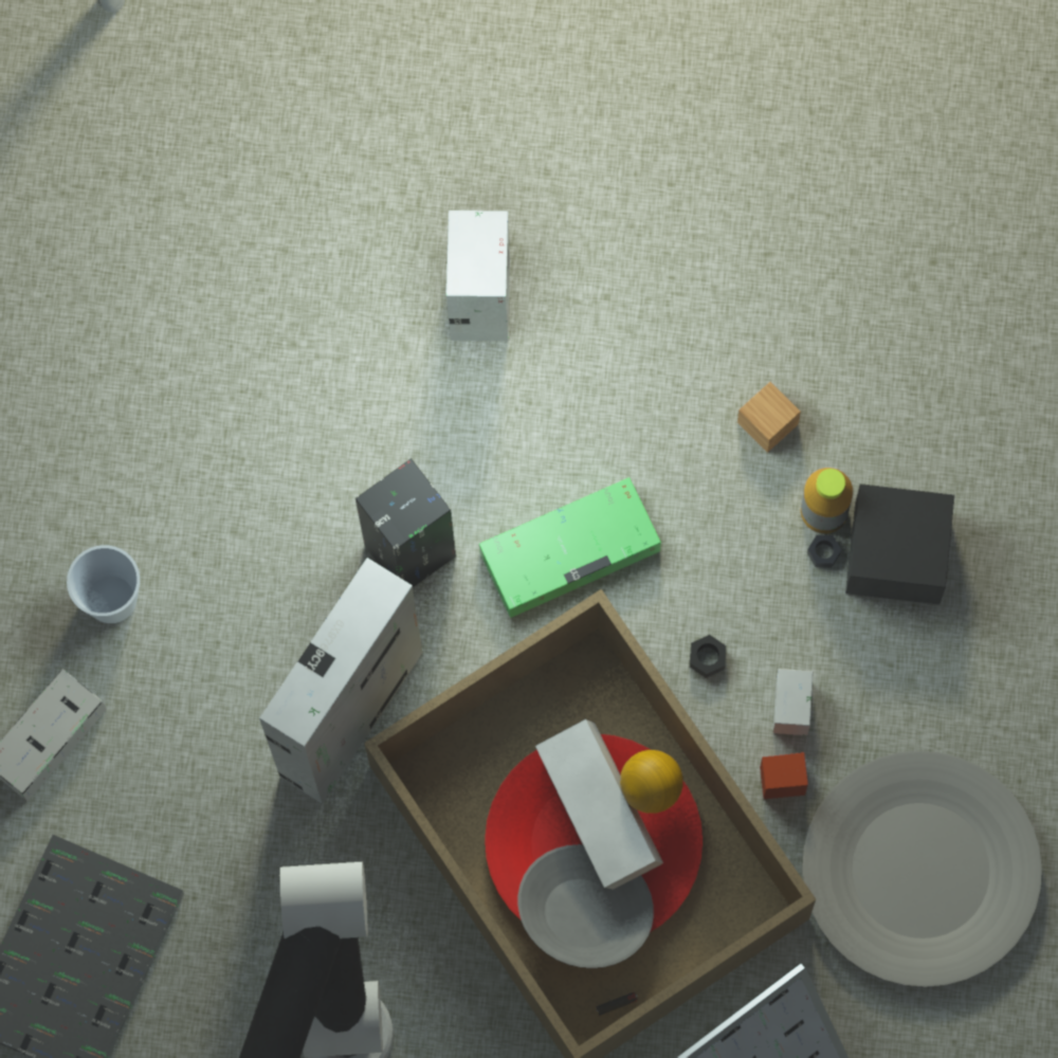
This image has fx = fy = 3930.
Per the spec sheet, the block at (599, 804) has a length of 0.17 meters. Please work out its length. 0.17 meters
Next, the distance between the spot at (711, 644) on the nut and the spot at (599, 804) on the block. 0.23 meters
